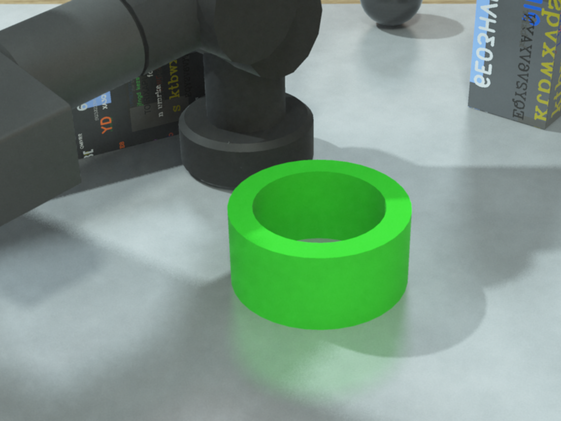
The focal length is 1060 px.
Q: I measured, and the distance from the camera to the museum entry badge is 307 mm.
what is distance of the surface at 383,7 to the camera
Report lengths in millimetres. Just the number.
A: 907
